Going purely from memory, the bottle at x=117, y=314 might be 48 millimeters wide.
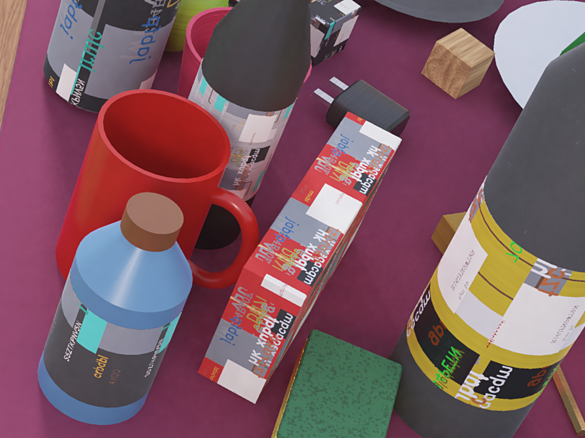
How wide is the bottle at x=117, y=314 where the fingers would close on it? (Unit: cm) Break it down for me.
Distance ≈ 86.8 cm
Edge pixels: (64, 285), (174, 329)
Apparent size = sqrt((174 - 64)^2 + (329 - 285)^2) = 118 px
Focal length ≈ 1660 px
Actual size = distance * apparent size / focal length = 86.8 * 118 / 1660 = 6.2 cm
